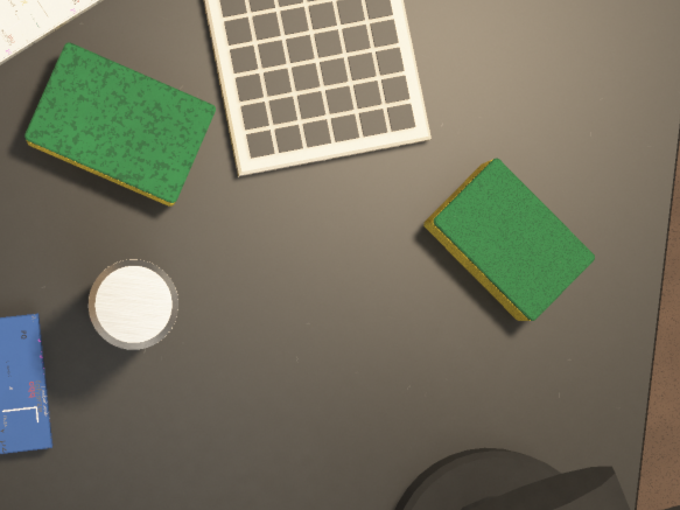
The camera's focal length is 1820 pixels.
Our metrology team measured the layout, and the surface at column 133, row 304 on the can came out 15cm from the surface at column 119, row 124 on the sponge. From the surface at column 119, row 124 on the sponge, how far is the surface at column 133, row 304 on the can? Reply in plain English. As the crow flies, the surface at column 119, row 124 on the sponge to the surface at column 133, row 304 on the can is 15cm.
